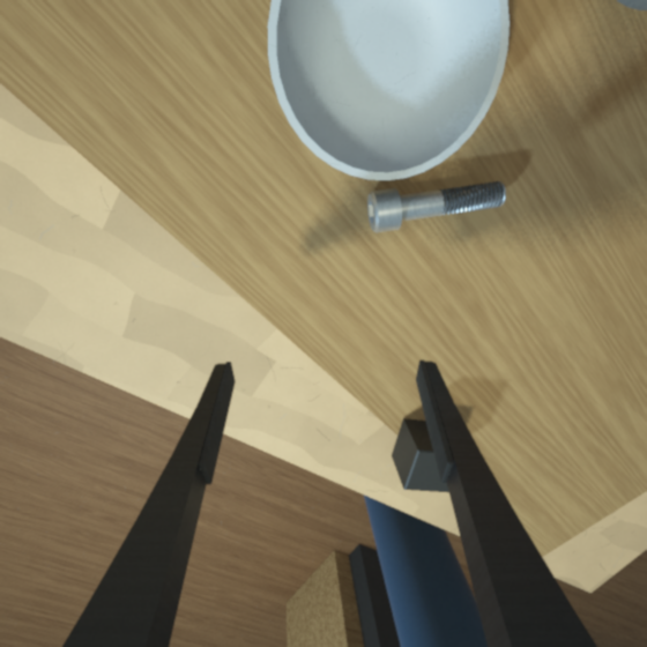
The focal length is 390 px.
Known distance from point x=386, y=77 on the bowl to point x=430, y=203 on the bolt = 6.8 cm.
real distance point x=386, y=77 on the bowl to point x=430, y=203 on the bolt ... 6.8 cm
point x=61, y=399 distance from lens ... 130.9 cm
